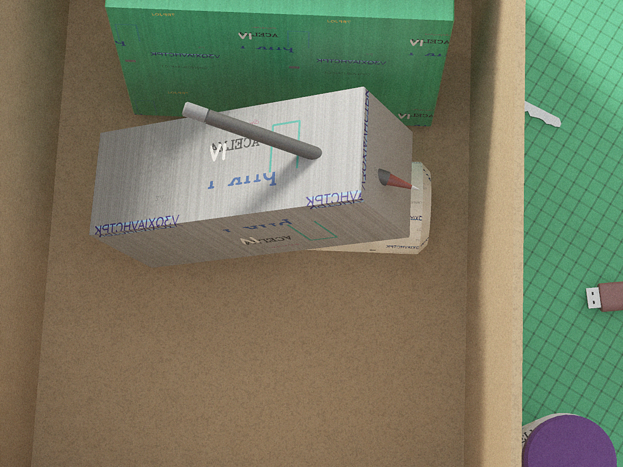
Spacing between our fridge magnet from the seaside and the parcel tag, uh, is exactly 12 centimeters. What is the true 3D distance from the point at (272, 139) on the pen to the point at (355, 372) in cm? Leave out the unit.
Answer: 21
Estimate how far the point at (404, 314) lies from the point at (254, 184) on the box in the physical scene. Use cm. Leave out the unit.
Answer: 18
